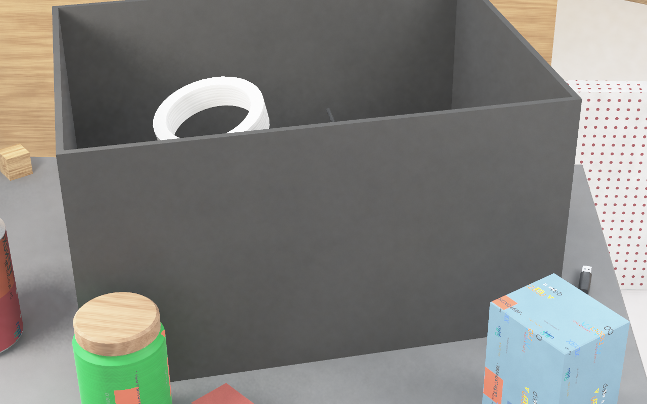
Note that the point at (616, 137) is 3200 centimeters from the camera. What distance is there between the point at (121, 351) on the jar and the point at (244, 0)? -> 41.8 centimeters
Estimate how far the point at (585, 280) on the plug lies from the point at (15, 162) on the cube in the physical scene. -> 60.8 centimeters
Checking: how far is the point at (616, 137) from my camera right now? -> It looks closer to 246.2 centimeters, so I'd double-check that 3200 centimeters.
